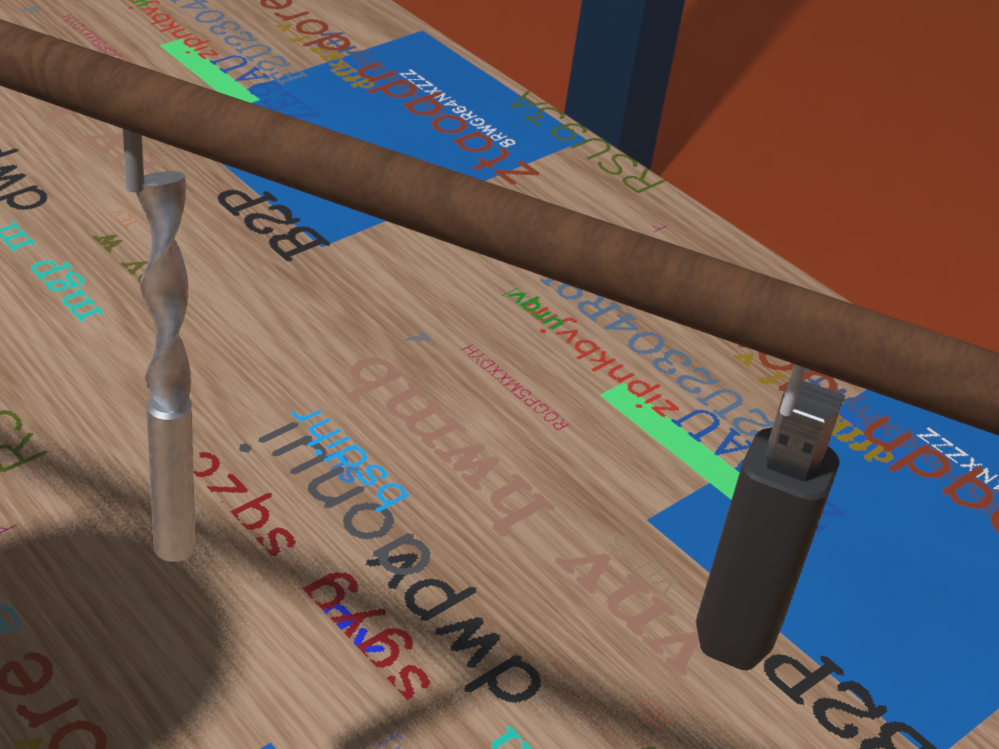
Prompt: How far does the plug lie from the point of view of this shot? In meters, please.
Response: 0.229

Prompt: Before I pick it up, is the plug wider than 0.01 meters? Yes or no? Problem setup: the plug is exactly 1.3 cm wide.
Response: yes

